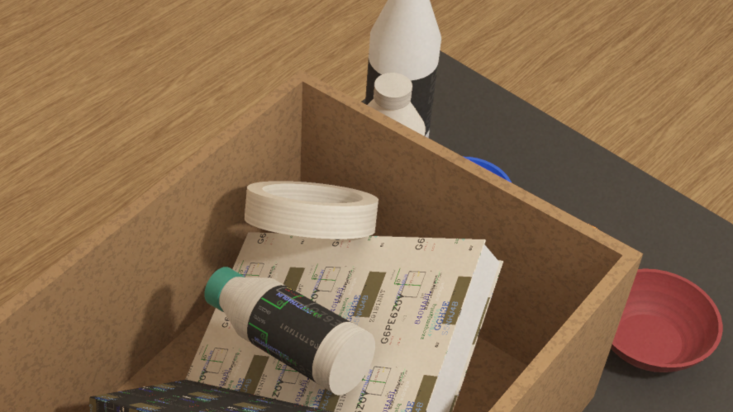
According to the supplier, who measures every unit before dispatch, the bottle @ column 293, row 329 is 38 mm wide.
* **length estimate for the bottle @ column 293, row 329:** 110 mm
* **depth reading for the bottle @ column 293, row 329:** 675 mm
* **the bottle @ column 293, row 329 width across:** 38 mm
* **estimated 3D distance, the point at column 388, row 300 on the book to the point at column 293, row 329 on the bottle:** 67 mm
